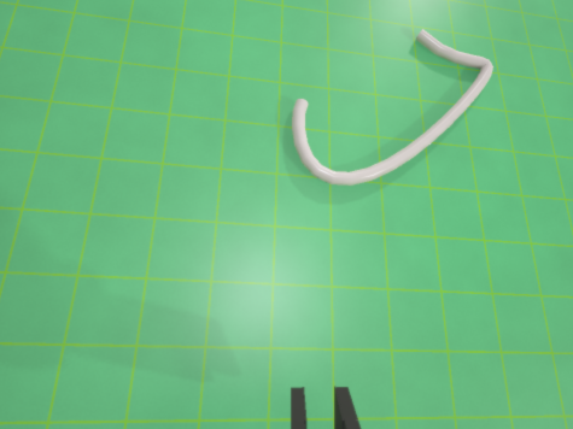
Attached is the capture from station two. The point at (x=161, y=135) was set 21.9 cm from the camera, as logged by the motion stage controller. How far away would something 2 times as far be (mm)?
438

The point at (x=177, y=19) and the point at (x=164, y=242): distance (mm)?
152

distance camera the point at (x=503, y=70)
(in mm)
280

